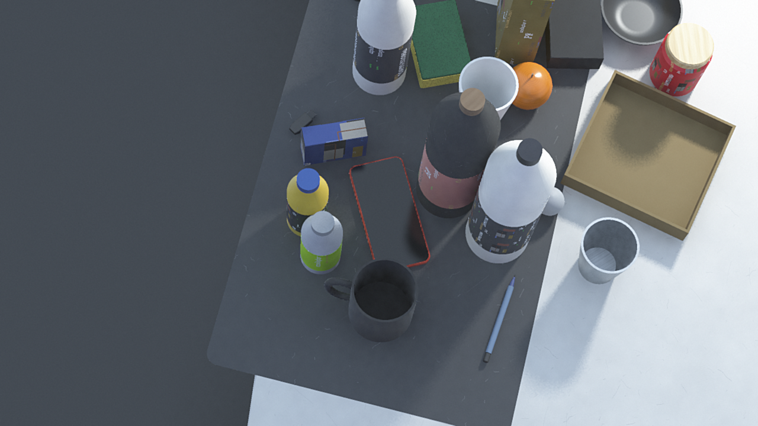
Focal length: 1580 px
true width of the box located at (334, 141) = 0.09 metres
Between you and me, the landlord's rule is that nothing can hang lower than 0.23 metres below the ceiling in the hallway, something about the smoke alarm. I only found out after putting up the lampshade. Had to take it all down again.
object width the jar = 0.07 metres
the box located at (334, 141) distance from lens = 2.12 metres
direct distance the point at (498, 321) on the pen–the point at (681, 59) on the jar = 0.44 metres
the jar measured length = 0.11 metres
